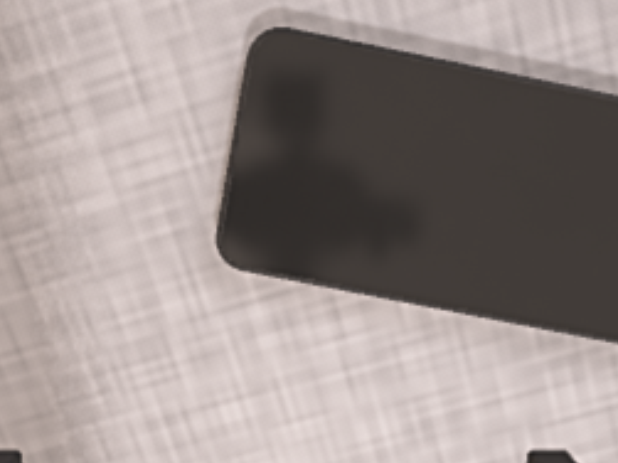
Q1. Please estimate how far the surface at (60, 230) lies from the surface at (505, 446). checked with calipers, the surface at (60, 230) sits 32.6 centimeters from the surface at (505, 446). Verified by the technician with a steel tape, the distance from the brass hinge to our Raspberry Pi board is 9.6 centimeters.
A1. 32.6 centimeters.

